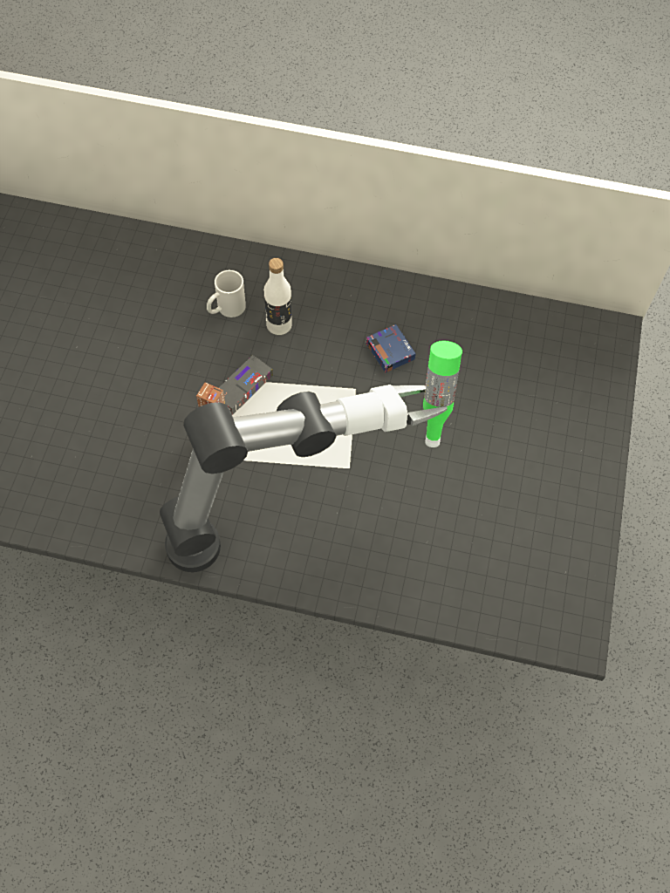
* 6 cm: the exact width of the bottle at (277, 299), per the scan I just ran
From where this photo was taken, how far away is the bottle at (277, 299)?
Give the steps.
Physical size ≈ 6.0 cm (from the question)
Edges: (264, 296), (290, 296)
Apparent size = 290 - 264 = 26 px
Focal length ≈ 1020 px
Depth = focal length × physical size / apparent size = 1020 × 6.0 / 26 = 235.4 cm
